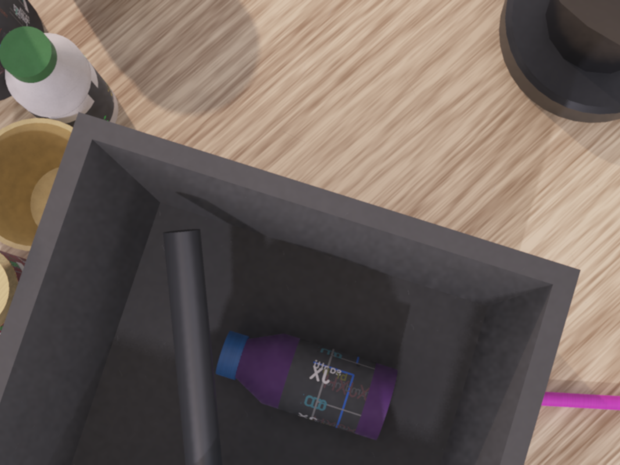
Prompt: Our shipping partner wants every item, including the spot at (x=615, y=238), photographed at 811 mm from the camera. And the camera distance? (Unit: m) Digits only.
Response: 0.746

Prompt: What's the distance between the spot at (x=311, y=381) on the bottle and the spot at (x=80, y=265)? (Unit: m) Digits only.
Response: 0.176

